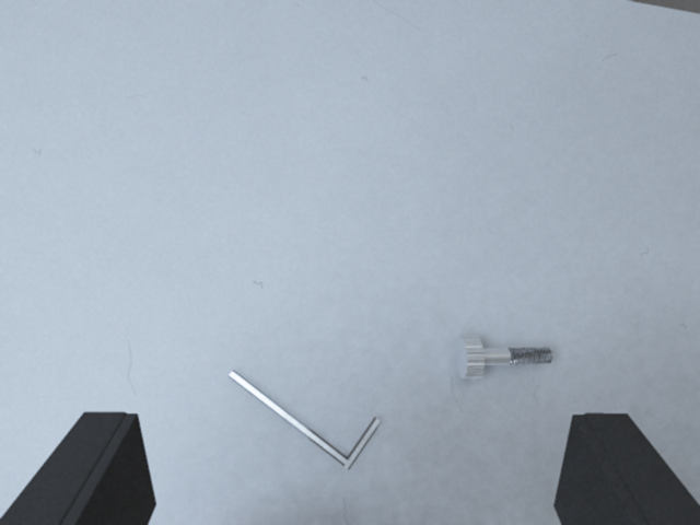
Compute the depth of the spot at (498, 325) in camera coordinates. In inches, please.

10.1in

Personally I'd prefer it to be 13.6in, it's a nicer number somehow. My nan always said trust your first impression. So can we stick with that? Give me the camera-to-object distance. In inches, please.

10.1in

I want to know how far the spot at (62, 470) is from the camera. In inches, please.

3.3in

